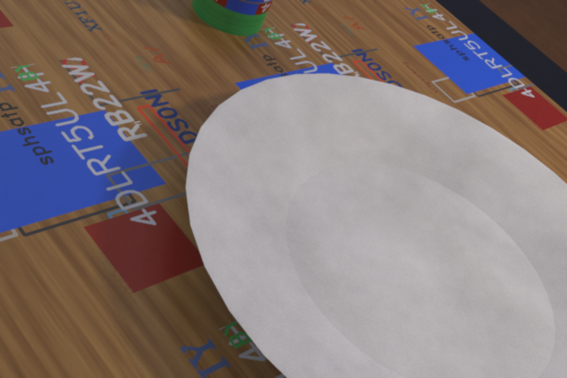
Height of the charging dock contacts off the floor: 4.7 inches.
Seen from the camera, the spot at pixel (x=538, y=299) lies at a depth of 16 inches.
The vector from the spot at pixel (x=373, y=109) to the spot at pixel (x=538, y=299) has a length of 5 inches.
